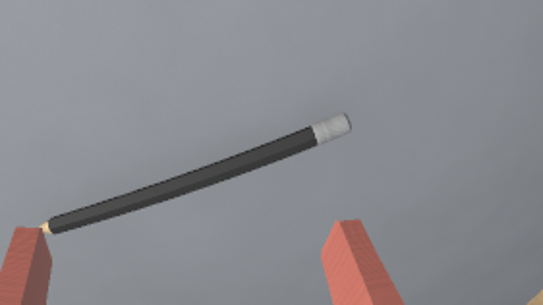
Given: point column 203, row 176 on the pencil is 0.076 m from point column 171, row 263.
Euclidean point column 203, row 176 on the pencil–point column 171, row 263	0.076 m
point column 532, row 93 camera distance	0.201 m
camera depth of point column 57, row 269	0.21 m
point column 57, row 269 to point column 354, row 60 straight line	0.191 m
